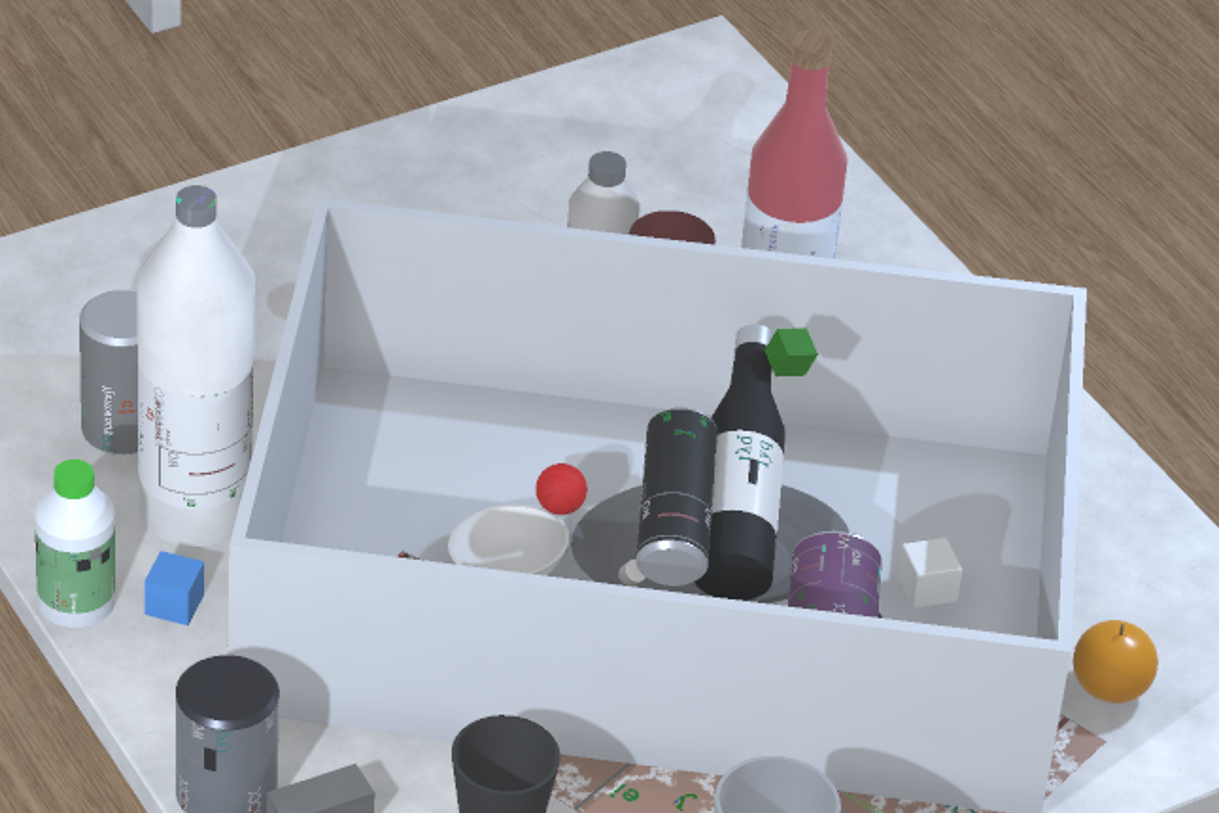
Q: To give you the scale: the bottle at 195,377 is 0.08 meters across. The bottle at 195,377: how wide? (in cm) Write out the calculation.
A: Real size ≈ 8.0 cm (as stated)
There's nothing to calculate: the width is 8.0 cm.
